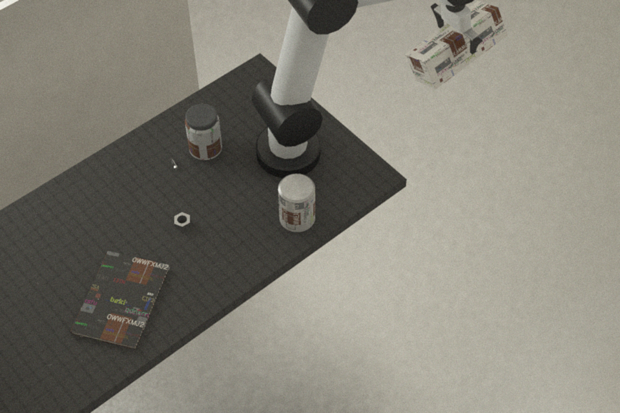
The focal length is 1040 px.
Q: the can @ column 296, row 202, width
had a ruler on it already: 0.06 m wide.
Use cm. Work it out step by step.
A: Actual size ≈ 6.0 cm (given)
Answer: 6.0 cm
